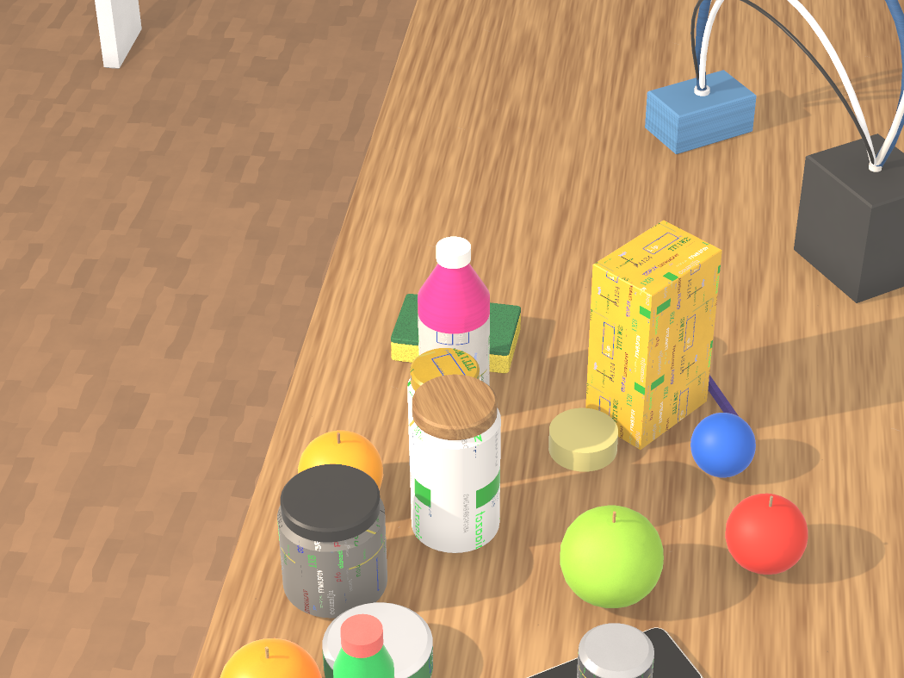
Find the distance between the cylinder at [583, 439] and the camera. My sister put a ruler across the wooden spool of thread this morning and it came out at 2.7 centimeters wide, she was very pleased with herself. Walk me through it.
Actual span ≈ 6.0 cm
Edges: (549, 440), (617, 440)
Apparent span = 617 − 549 = 68 px
Focal length ≈ 1860 px
Depth = focal length × actual span / apparent span = 1860 × 6.0 / 68 = 164.1 cm
